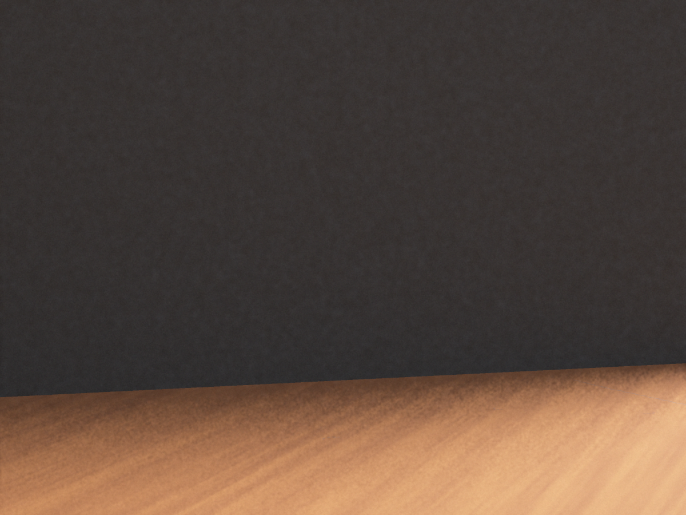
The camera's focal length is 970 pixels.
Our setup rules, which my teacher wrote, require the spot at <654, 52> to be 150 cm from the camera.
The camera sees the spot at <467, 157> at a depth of 27.1 cm.
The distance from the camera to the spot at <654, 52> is 27.8 cm.
